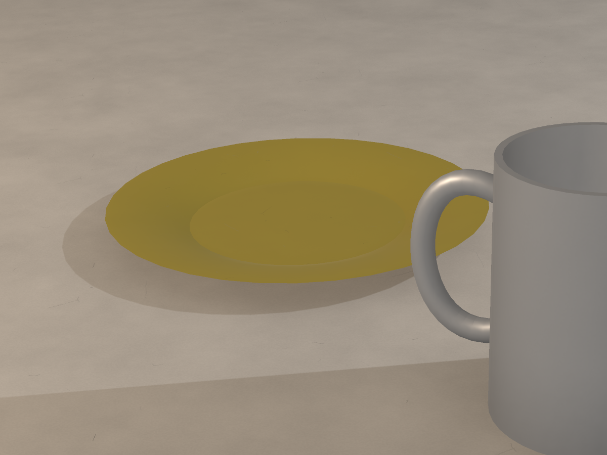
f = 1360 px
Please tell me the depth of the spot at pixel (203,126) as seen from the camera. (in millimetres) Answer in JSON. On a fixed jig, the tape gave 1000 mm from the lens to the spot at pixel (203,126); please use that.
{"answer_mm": 1000}

